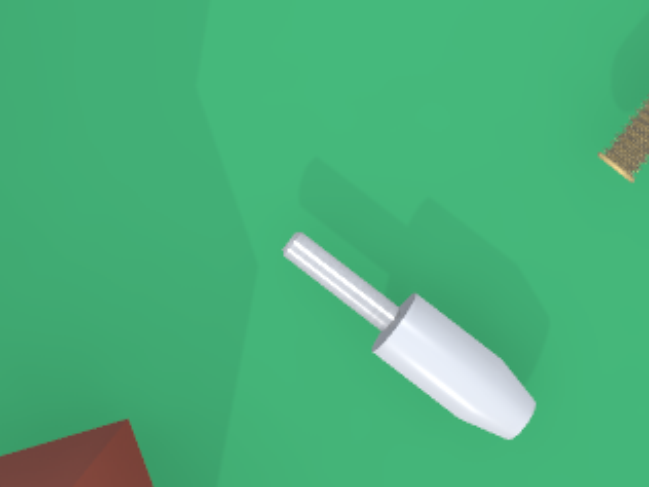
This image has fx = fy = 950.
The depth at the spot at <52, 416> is 146mm.
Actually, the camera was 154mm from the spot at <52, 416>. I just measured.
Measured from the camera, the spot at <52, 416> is 154mm away.
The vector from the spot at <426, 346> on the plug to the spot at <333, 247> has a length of 21mm.
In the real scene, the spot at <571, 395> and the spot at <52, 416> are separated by 80mm, point to point.
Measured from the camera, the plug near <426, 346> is 133mm away.
